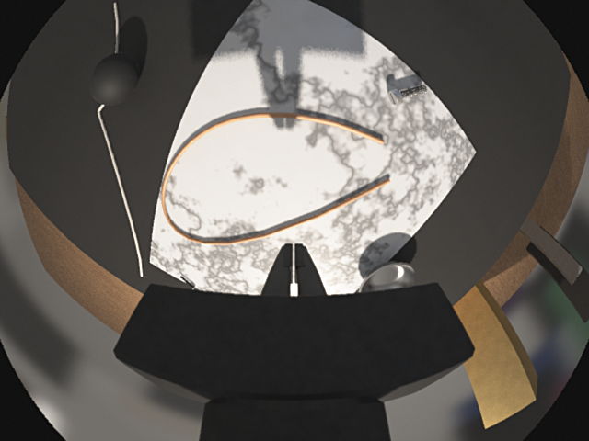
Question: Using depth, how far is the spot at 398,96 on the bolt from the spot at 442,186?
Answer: About 11.8 centimetres

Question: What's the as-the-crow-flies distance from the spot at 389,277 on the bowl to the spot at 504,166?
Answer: About 24.9 centimetres

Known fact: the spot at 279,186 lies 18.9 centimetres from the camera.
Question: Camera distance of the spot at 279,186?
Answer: 18.9 centimetres

